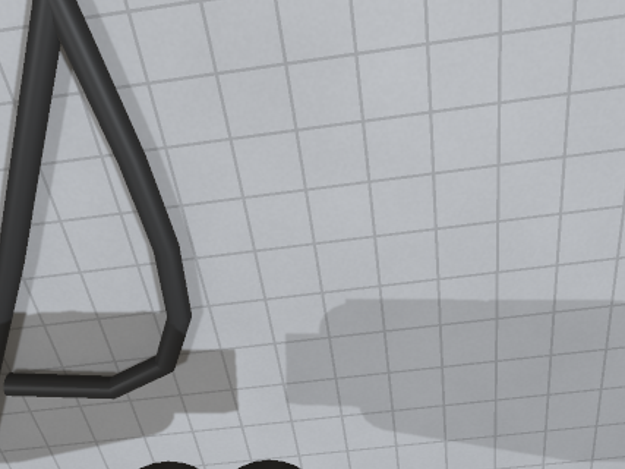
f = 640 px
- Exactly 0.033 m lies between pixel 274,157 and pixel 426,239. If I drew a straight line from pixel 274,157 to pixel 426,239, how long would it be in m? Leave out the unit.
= 0.033
